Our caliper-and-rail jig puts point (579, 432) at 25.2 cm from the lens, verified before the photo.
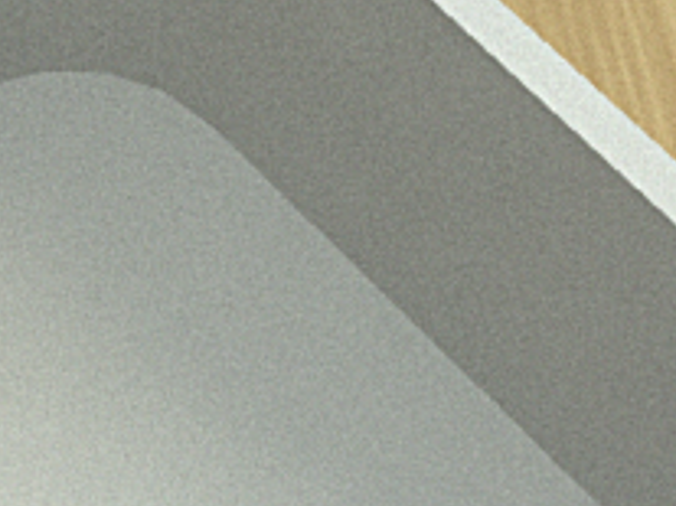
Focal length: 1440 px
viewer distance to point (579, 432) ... 25.2 cm.
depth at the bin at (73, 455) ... 25.8 cm.
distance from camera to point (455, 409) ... 27.1 cm.
